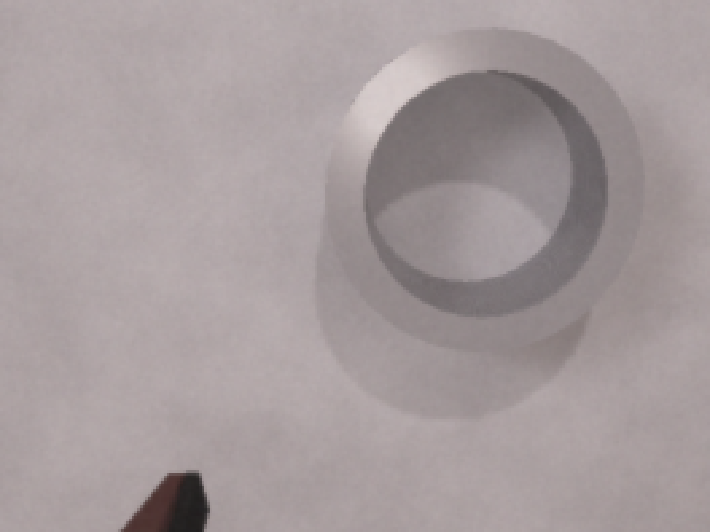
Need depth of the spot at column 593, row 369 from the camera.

about 31.3 cm

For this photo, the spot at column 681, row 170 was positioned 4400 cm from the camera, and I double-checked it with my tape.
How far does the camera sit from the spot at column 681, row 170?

4400 cm can't be right. It looks like about 29.5 cm.

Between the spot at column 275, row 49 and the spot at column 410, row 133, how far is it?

about 5.3 cm

